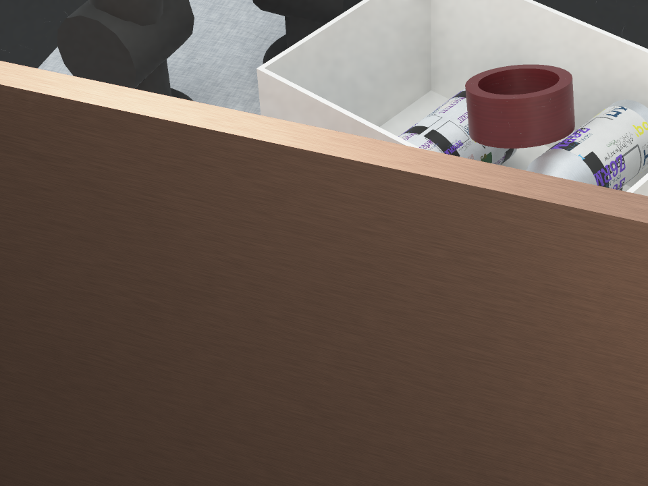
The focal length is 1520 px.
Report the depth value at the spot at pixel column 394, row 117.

1.67 meters

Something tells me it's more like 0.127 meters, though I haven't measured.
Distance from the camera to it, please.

1.67 meters

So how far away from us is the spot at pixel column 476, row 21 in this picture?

1.596 meters

